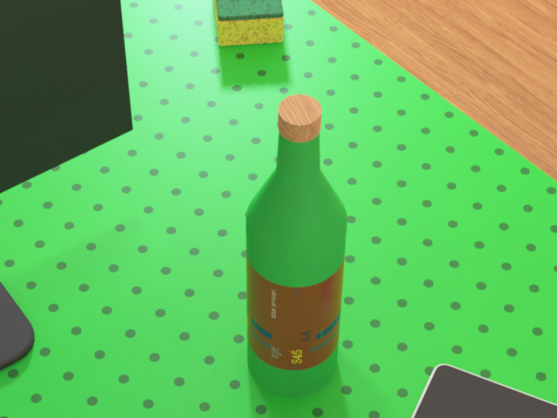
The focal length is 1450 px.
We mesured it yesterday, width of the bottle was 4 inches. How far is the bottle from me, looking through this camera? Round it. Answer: 57 inches
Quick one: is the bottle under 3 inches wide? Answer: No
